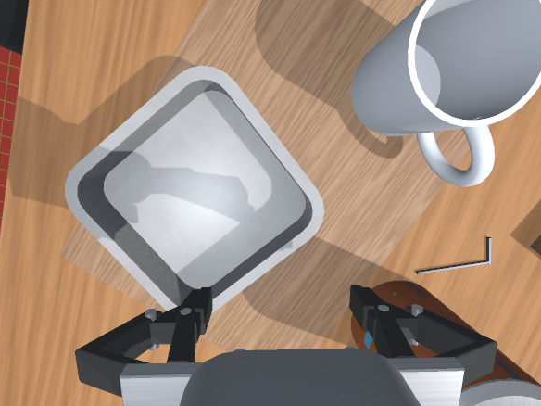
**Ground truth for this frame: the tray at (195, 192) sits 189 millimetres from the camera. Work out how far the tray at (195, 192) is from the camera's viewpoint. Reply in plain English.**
No need to estimate: it's 189 millimetres.

